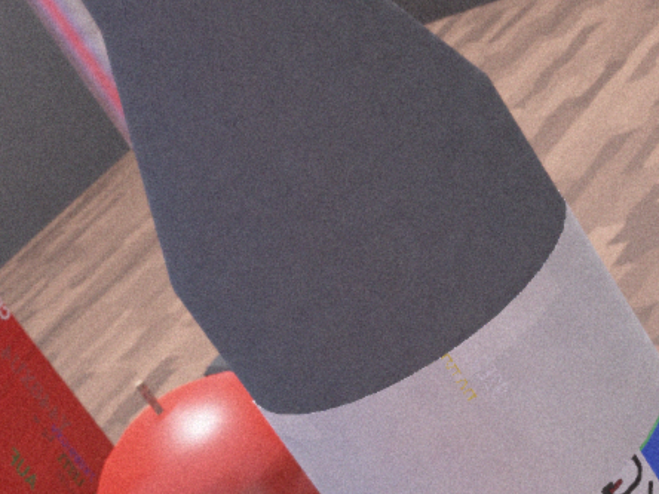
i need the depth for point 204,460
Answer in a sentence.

Along the camera's viewing axis, point 204,460 is 0.391 metres out.

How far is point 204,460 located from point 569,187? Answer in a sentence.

Taking depth into account, point 204,460 and point 569,187 are 0.22 metres apart.

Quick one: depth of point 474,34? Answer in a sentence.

Seen from the camera, point 474,34 lies at a depth of 0.793 metres.

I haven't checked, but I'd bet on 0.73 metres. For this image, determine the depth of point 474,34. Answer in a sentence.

The camera depth at point 474,34 is 0.793 metres.

